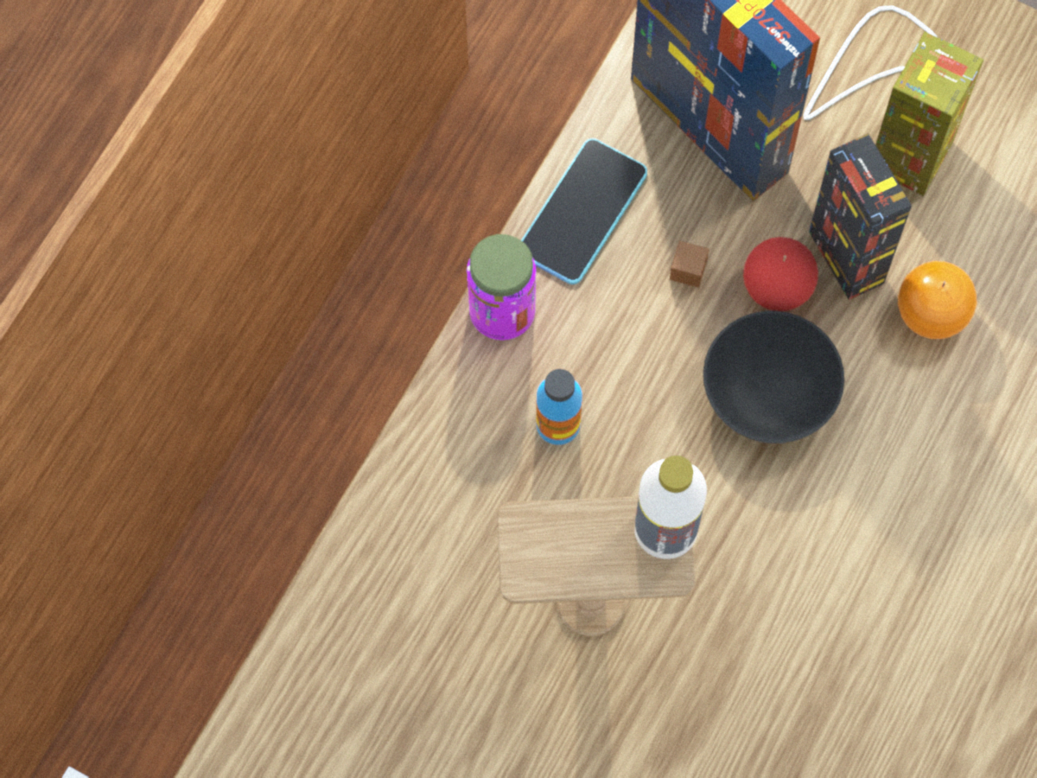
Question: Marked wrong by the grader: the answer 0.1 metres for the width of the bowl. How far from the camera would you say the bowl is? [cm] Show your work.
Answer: True size ≈ 14.1 cm
Edges: (724, 327), (822, 425)
Size in the image = √((822 - 724)² + (425 - 327)²) = 139 px
Focal length ≈ 2420 px
Depth = focal length × true size / size in the image = 2420 × 14.1 / 139 = 245.5 cm
